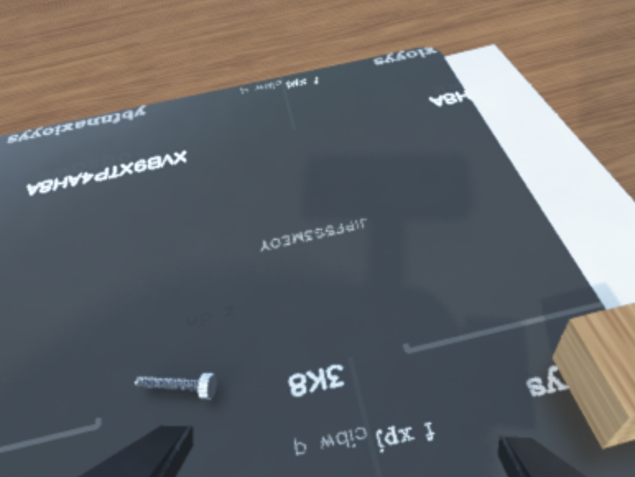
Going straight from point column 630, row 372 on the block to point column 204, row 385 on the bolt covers 6 inches.
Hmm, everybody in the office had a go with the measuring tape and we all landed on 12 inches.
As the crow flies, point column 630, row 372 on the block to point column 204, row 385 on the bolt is 12 inches.
